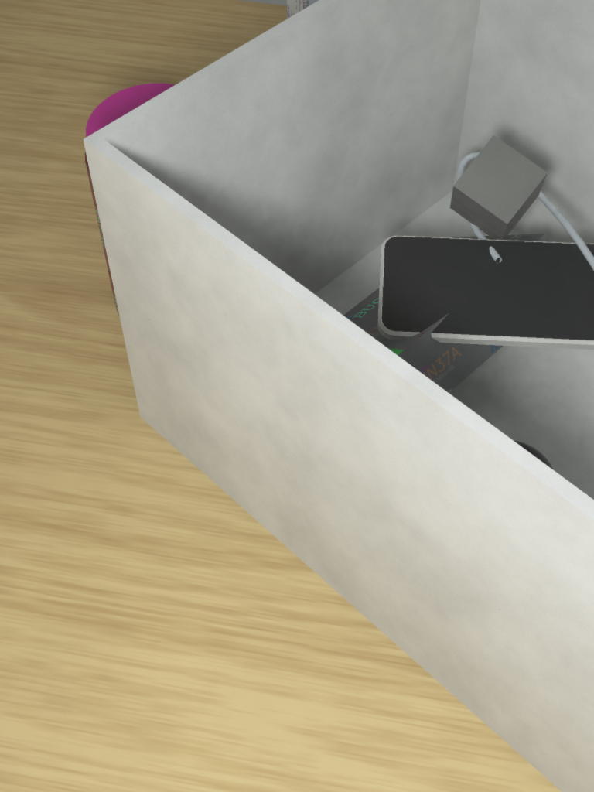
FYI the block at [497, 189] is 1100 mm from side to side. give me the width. Roughly 43 mm. The 1100 mm figure must have the wrong number or unit.
